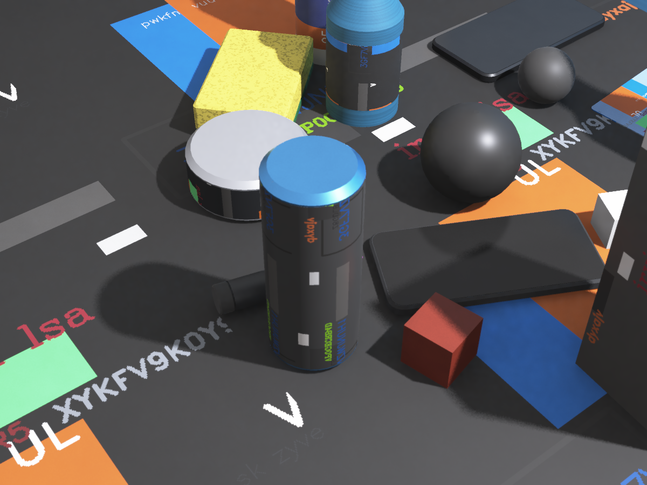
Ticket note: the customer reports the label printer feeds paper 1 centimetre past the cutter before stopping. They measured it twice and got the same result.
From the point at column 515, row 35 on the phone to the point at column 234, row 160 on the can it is 29.4 centimetres.
